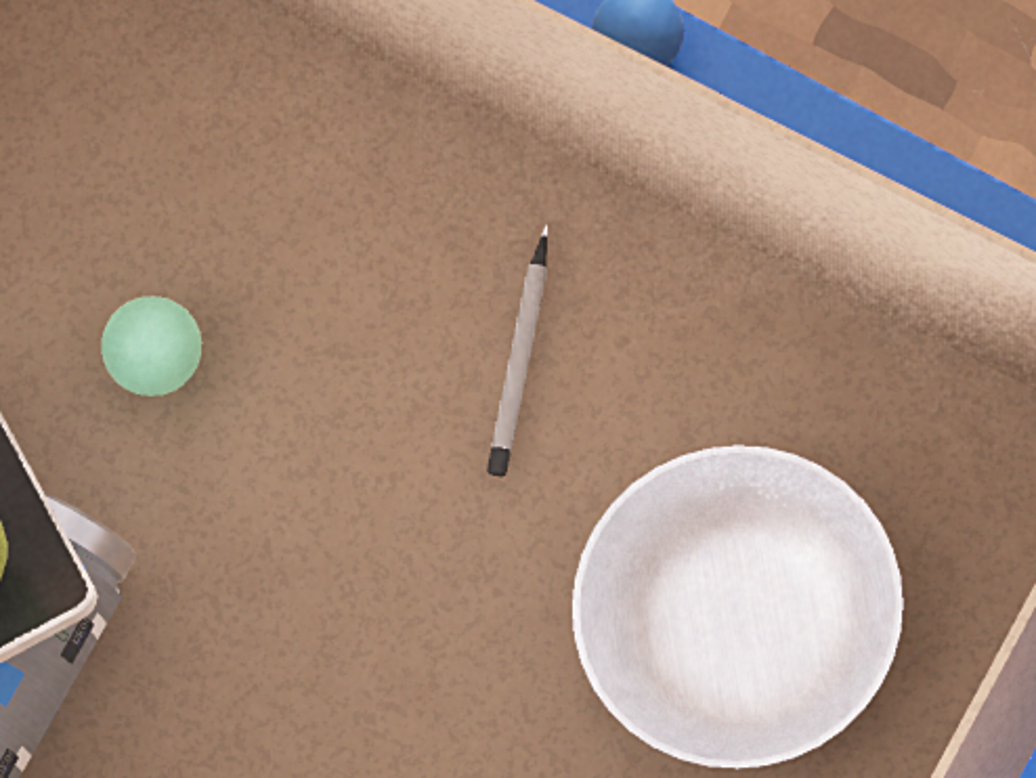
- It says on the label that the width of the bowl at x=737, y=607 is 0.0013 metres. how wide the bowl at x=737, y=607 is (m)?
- It looks closer to 0.14 metres, so I'd double-check that 0.0013 metres.
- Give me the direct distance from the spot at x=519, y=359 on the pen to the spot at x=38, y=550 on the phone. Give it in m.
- Roughly 0.23 metres.
